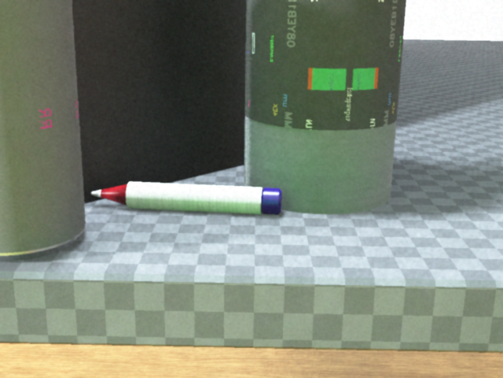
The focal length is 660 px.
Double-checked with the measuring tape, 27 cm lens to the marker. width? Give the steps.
Distance = 27.0 cm, as given
Endpoints: (186, 210), (187, 184)
Size in the image = sqrt((187 - 186)**2 + (210 - 184)**2) = 26 px
Physical size = distance * size in the image / focal length = 27.0 * 26 / 660 = 1.1 cm
